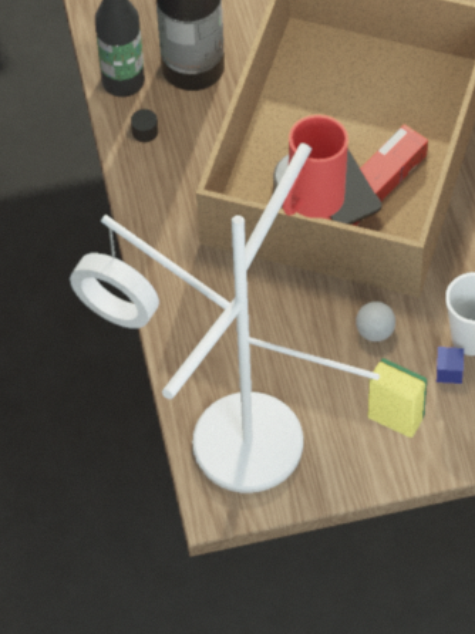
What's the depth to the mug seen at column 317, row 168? approximately 2.88m
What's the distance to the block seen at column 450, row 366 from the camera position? approximately 3.19m
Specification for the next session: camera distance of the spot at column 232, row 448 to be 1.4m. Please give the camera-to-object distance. approximately 3.16m
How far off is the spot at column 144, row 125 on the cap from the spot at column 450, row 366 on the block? approximately 0.55m
